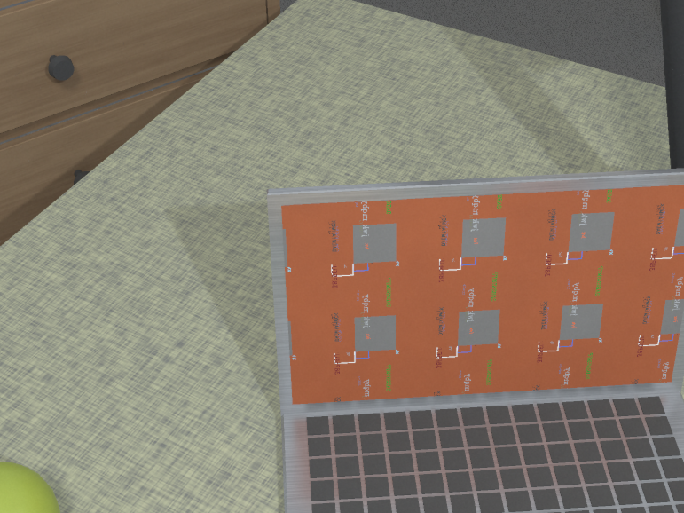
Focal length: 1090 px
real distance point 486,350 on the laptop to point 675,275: 14.2 cm.
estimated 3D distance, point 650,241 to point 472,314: 13.2 cm.
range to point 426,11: 269.1 cm.
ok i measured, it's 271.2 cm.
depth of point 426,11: 271.2 cm.
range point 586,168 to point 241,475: 47.2 cm.
